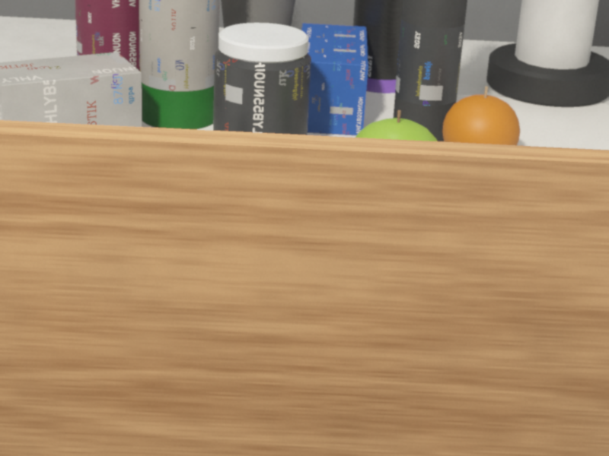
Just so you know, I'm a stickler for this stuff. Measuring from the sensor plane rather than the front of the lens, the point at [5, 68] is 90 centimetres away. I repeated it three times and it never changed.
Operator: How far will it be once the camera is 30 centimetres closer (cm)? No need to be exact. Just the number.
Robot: 60
